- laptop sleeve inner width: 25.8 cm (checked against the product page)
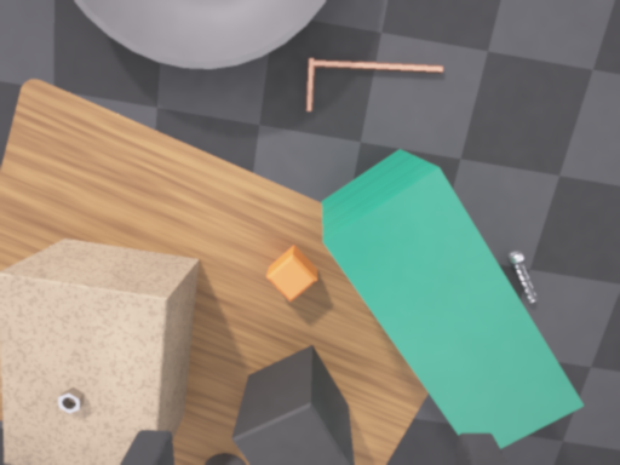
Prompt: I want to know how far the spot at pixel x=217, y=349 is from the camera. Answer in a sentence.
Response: The spot at pixel x=217, y=349 sits 27.1 cm from the camera.

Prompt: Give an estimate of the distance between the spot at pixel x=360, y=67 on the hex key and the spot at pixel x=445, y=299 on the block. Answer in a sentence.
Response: Between the spot at pixel x=360, y=67 on the hex key and the spot at pixel x=445, y=299 on the block, the distance is 12.4 cm.

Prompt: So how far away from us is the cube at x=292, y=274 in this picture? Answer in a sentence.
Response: The z-distance from the camera to the cube at x=292, y=274 is 23.6 cm.

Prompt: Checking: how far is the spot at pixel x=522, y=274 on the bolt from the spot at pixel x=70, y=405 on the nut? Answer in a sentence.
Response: The segment joining the spot at pixel x=522, y=274 on the bolt and the spot at pixel x=70, y=405 on the nut has a length of 24.6 cm.

